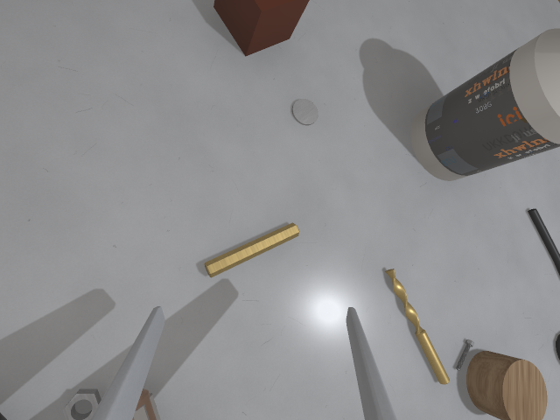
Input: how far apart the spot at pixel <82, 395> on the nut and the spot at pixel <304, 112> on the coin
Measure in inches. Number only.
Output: 7.8
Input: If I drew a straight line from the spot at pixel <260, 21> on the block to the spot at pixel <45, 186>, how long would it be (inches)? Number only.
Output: 5.8
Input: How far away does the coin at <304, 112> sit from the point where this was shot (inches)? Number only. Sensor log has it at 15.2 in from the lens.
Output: 15.2
